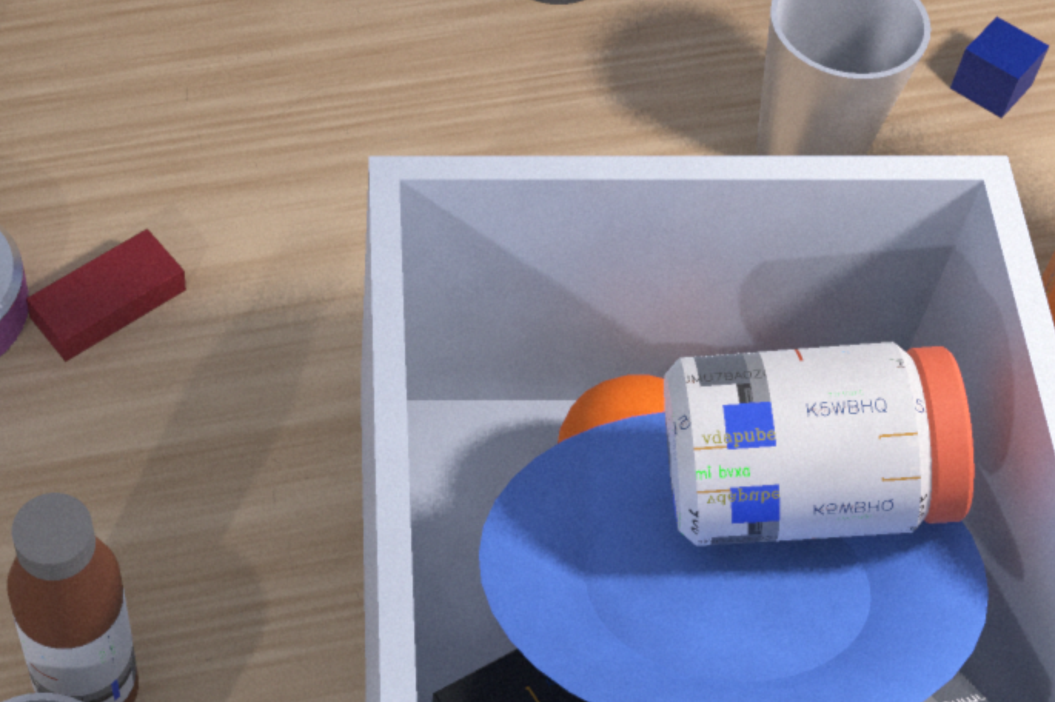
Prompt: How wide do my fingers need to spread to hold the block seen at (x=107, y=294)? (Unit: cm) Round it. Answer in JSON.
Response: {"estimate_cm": 4}

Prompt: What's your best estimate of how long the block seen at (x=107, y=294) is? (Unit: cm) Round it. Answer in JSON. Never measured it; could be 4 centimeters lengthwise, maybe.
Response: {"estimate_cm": 7}

